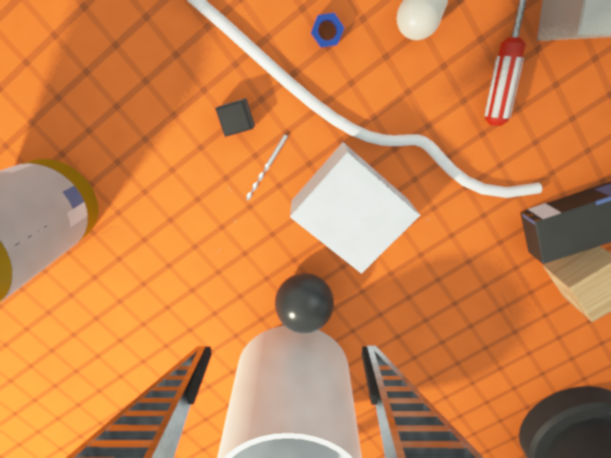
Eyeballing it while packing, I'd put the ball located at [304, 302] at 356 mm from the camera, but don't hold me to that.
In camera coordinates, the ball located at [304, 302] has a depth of 257 mm.
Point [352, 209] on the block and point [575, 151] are 148 mm apart.
